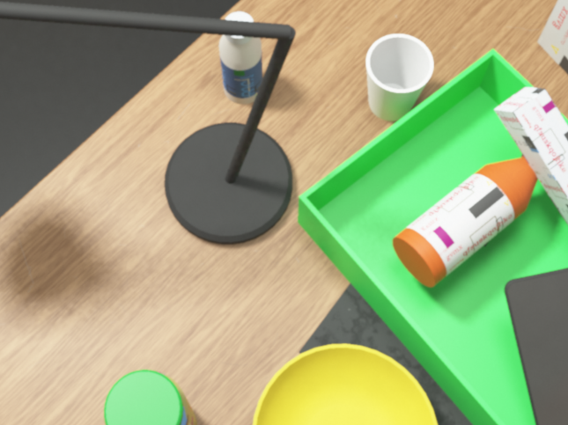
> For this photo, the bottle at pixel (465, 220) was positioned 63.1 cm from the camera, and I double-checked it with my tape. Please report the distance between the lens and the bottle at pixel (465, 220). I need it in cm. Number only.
63.1
